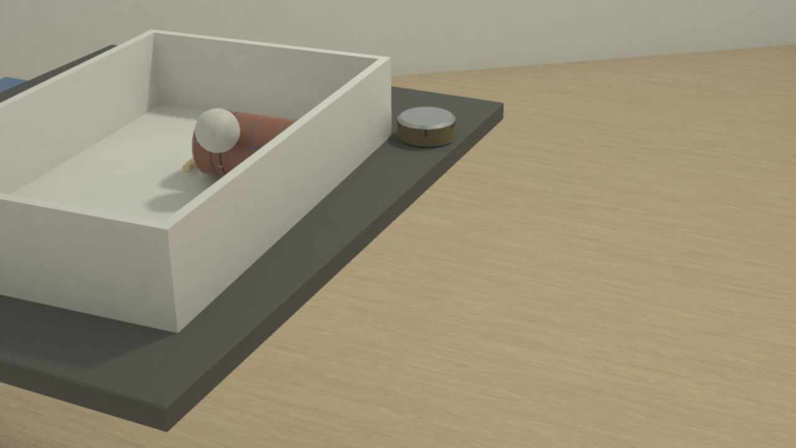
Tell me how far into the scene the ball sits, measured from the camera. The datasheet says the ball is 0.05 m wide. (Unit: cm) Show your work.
True size = 5.0 cm (your figure)
Endpoints: (201, 114), (233, 146)
Size in pixels = sqrt((233 - 201)^2 + (146 - 114)^2) = 45 px
Focal length: about 1140 px
Distance = focal length * true size / size in pixels = 1140 * 5.0 / 45 = 126.7 cm
